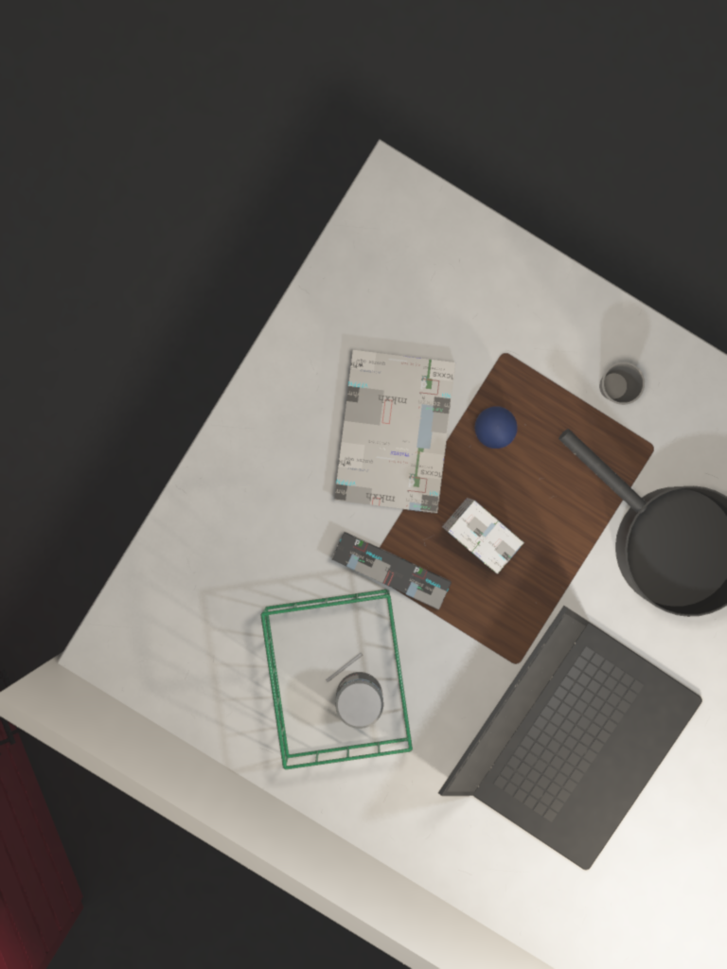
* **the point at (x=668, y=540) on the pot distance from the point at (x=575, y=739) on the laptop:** 35 centimetres
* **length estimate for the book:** 24 centimetres
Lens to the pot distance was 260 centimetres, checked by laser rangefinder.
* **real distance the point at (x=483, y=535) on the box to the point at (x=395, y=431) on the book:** 25 centimetres
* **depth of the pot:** 260 centimetres
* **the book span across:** 16 centimetres
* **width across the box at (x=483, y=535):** 6 centimetres
